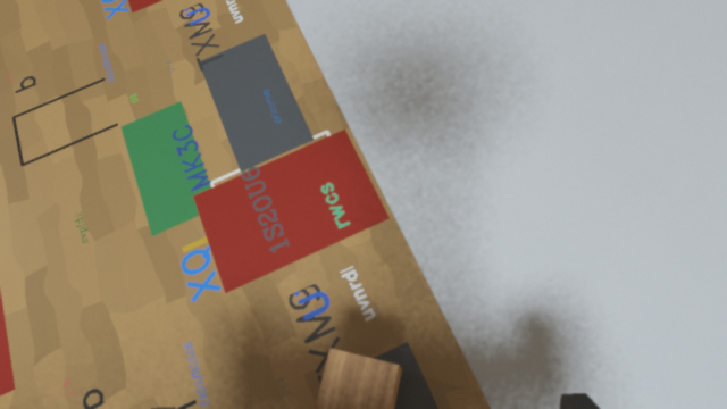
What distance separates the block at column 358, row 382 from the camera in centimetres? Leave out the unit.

16.2

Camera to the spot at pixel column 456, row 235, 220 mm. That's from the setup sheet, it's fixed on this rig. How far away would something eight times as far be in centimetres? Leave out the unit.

176

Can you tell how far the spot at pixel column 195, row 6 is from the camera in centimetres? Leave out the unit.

28.4

